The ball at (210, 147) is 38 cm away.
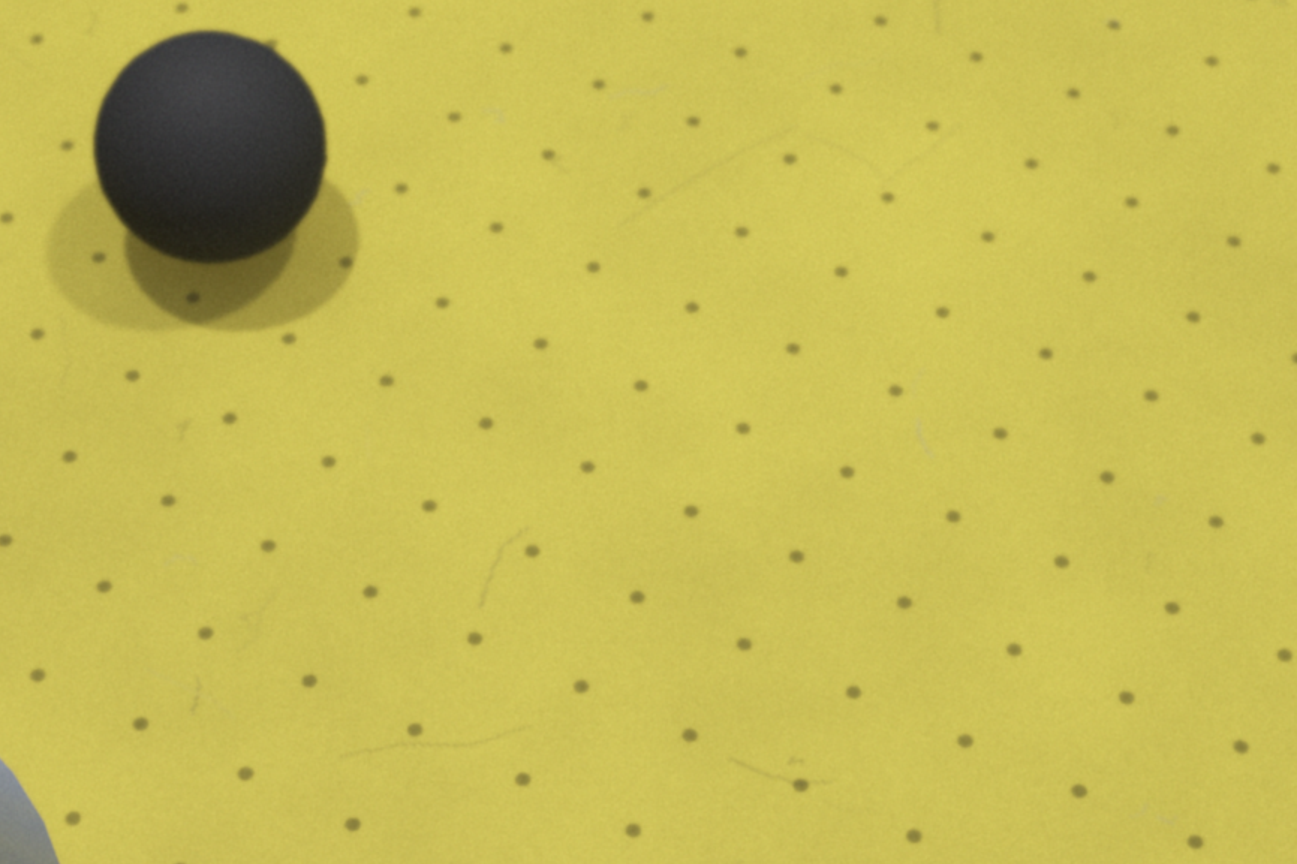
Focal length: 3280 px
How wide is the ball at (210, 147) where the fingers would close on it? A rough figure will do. 3 cm
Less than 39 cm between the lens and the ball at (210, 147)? yes
